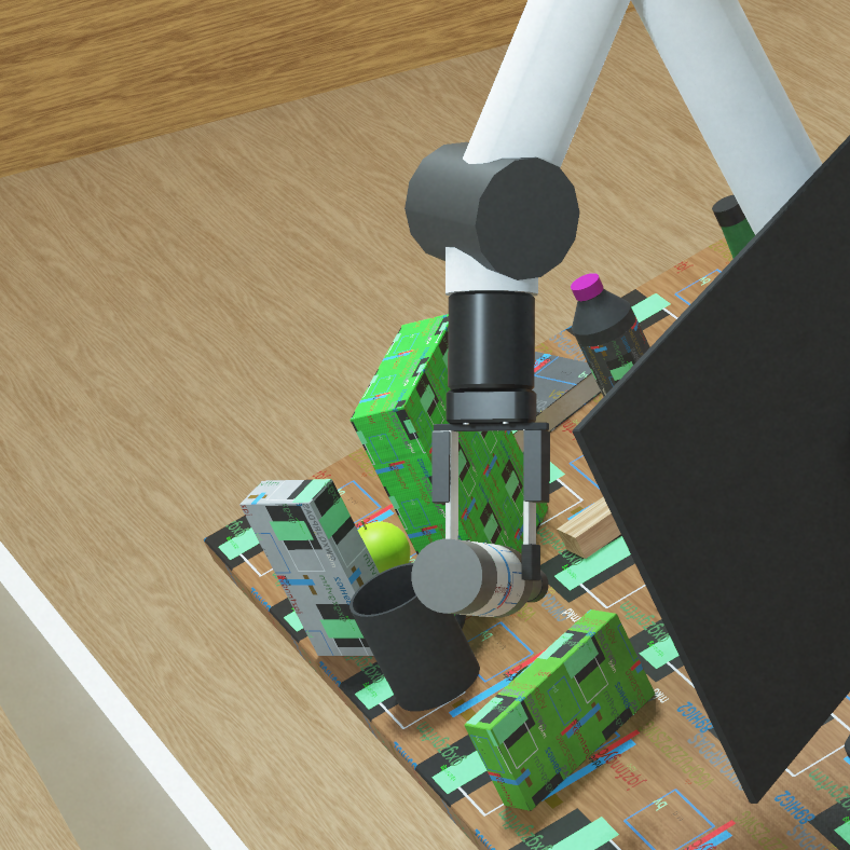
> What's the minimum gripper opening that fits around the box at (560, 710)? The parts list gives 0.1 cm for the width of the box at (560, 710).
It looks closer to 0.1 m, so I'd double-check that 0.1 cm.
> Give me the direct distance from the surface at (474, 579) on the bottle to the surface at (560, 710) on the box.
0.35 m
